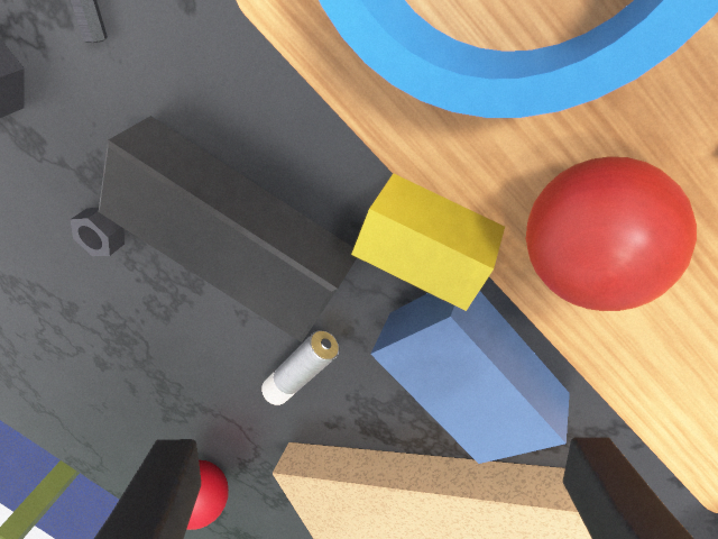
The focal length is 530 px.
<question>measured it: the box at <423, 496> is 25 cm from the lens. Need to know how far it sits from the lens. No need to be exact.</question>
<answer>25 cm</answer>
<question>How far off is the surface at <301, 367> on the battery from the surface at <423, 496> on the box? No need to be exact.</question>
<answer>9 cm</answer>
